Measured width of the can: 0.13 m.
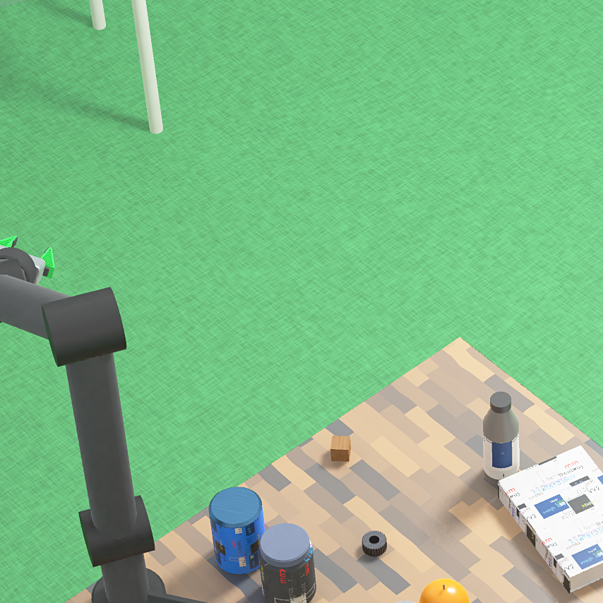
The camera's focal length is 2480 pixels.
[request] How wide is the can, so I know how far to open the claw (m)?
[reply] 0.13 m
